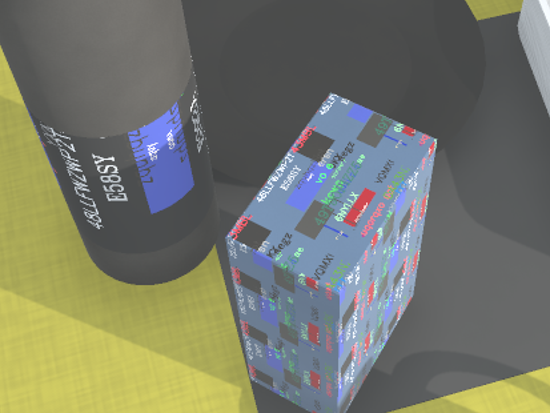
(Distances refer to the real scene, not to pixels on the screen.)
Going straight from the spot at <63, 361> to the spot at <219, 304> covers 10 centimetres.
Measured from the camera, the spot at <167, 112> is 48 centimetres away.
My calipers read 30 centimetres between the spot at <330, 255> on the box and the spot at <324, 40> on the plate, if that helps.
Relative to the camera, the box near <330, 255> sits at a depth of 40 centimetres.
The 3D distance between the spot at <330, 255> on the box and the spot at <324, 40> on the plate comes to 30 centimetres.
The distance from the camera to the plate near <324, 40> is 67 centimetres.
